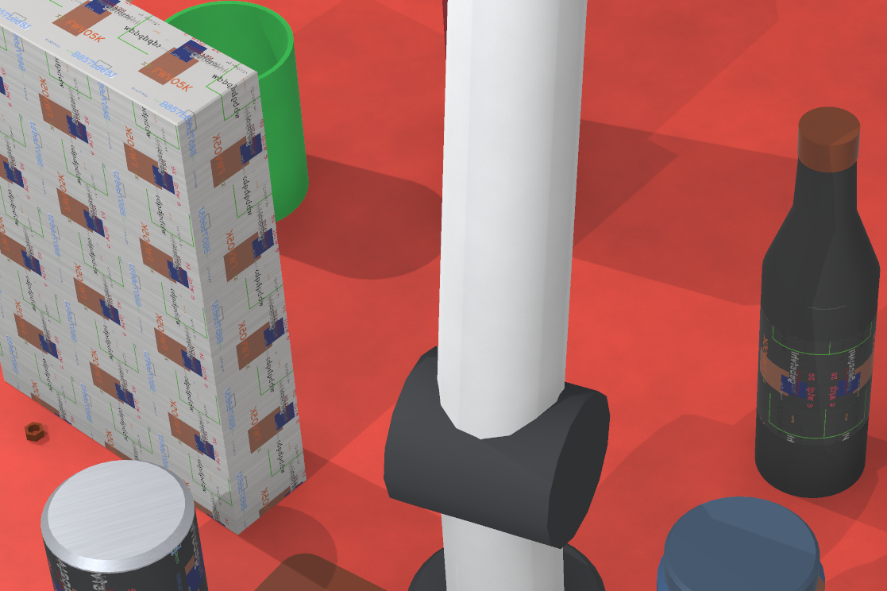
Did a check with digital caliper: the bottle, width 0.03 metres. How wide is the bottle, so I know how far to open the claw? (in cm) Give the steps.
Actual span = 3.0 cm (as stated)
There's nothing to calculate: the width is 3.0 cm.
